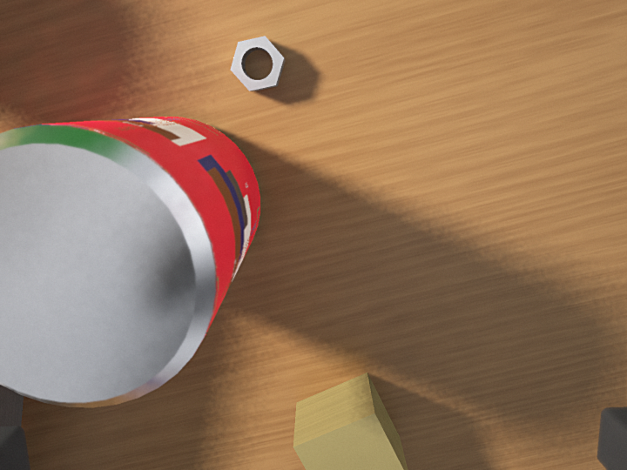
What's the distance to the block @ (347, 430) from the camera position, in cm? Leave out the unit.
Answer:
21.9
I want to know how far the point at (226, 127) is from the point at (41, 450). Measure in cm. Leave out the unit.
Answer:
19.1
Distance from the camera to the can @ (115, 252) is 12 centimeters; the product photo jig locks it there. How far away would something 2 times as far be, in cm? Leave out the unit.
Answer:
24
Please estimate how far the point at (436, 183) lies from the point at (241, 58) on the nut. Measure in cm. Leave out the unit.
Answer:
9.7
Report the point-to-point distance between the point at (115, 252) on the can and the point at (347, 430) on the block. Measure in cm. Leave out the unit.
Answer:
13.7
